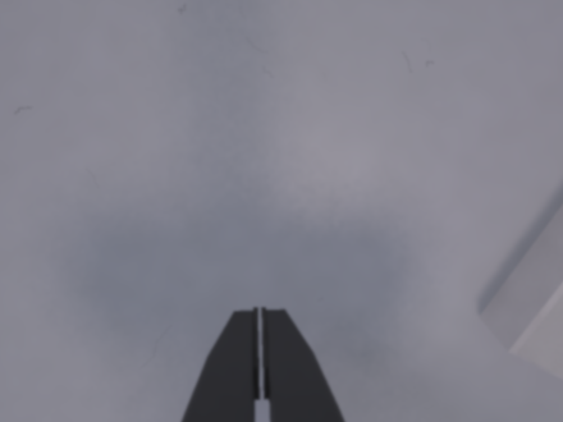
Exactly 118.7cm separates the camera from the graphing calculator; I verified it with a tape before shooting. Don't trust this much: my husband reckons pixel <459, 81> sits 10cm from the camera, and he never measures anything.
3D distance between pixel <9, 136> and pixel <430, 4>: 12.1cm
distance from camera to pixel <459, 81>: 13.7cm
